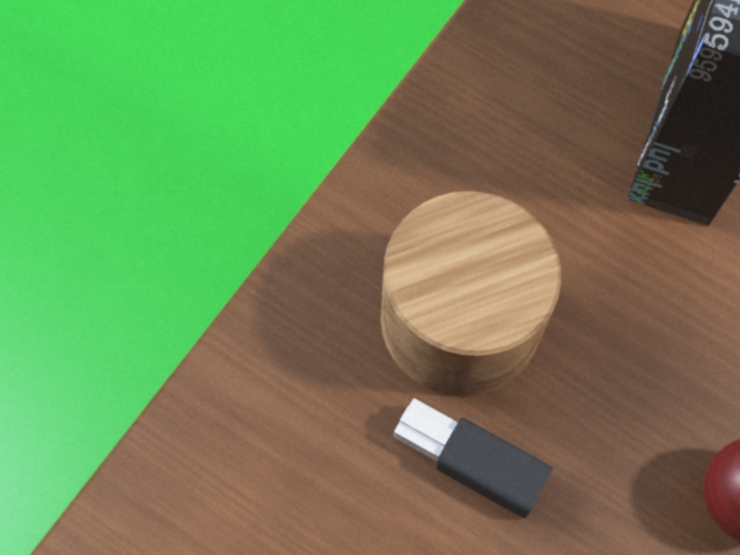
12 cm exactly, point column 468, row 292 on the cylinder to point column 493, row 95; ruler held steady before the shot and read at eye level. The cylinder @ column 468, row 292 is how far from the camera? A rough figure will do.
Approximately 39 cm.

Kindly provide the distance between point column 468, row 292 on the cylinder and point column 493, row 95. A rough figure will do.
12 cm.

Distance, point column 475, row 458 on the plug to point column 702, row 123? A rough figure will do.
Approximately 14 cm.

